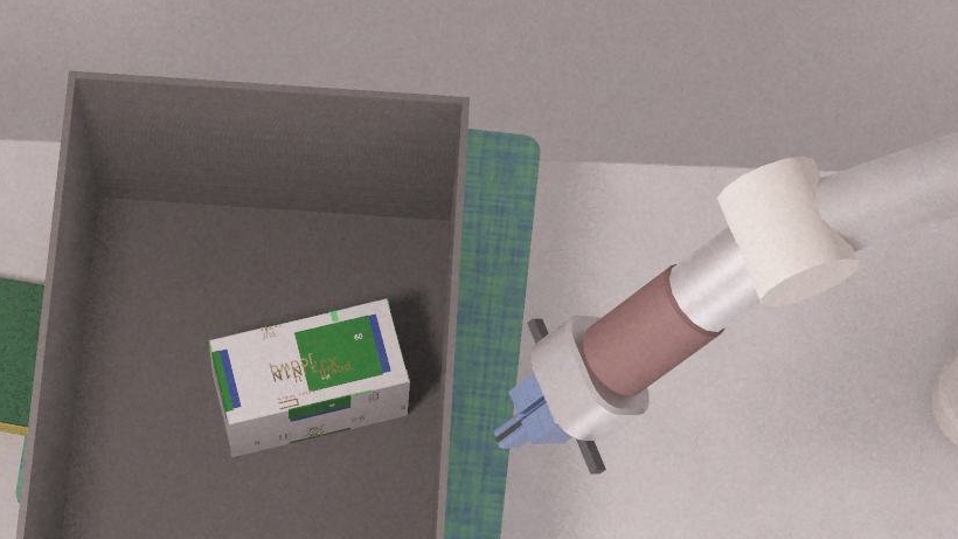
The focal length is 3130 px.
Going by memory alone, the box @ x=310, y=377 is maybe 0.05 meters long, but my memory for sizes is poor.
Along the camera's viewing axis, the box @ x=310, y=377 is 2.09 meters out.
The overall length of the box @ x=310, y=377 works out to 0.13 meters.
